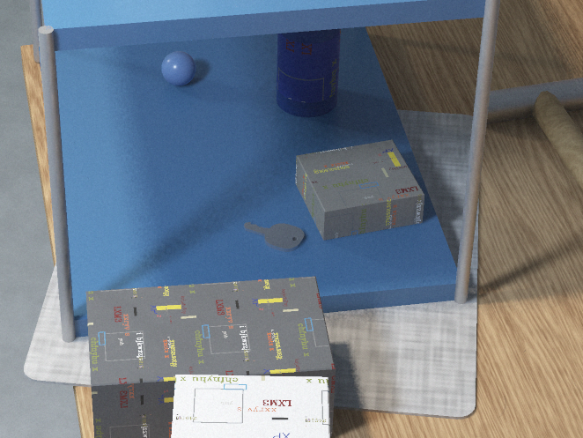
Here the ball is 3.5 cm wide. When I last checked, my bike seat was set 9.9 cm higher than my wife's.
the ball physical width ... 3.5 cm.
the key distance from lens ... 165 cm.
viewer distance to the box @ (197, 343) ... 145.3 cm.
